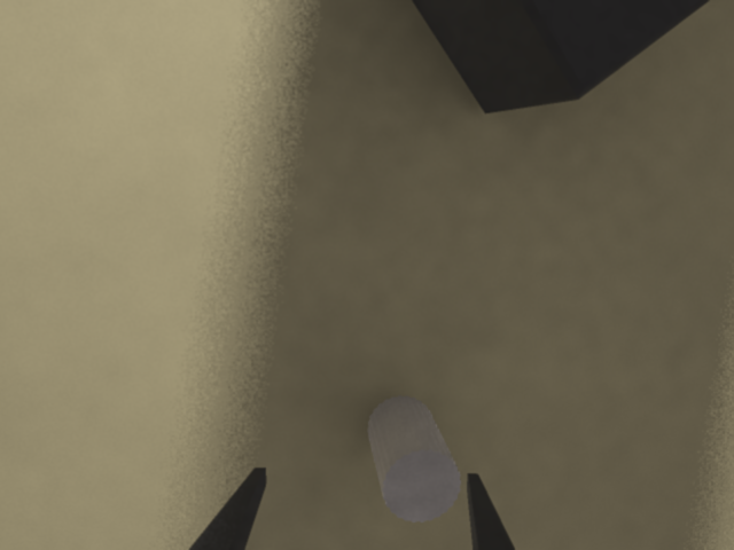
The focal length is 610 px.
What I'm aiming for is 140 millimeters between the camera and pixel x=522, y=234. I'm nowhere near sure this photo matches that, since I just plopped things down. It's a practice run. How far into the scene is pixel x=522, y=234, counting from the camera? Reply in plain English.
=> 159 millimeters.
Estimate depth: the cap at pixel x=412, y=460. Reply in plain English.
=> 136 millimeters from the camera.
